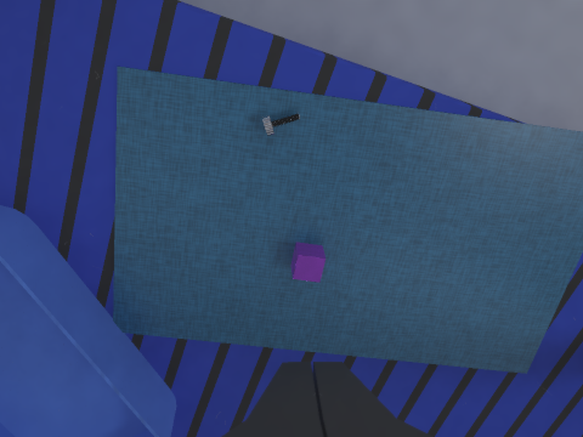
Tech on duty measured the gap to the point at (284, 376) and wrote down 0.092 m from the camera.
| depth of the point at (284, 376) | 0.092 m |
